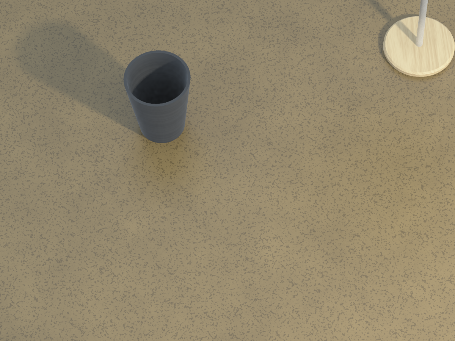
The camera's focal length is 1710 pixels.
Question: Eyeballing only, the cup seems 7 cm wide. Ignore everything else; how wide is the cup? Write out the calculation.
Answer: Distance ≈ 173.1 cm
Opposite edges: (132, 106), (189, 85)
Size in pixels = √((189 − 132)² + (106 − 85)²) = 61 px
Physical size = distance × size in pixels / focal length = 173.1 × 61 / 1710 = 6.2 cm
